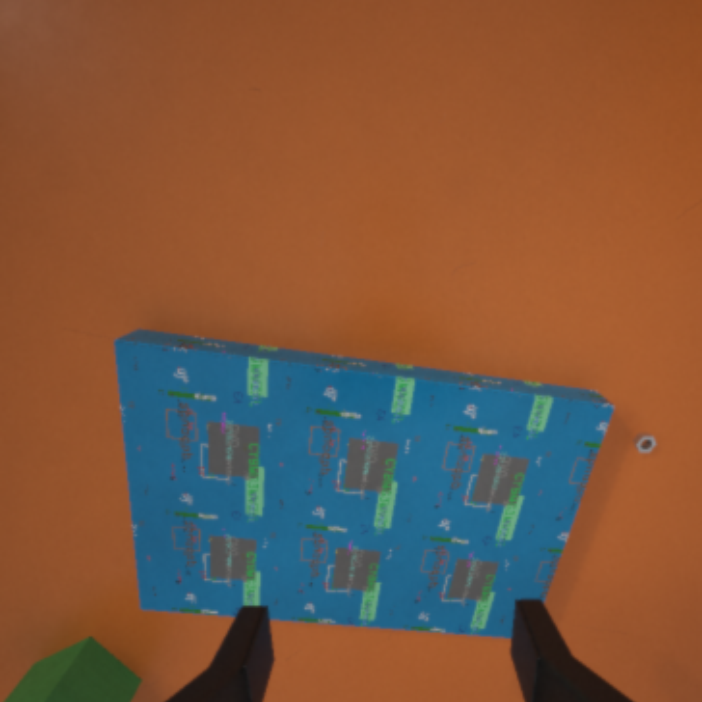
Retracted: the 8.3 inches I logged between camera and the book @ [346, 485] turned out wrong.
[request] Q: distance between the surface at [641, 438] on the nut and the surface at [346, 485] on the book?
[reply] 6.4 inches
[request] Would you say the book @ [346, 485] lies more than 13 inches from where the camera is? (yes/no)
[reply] no
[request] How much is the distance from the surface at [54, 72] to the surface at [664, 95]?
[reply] 9.8 inches
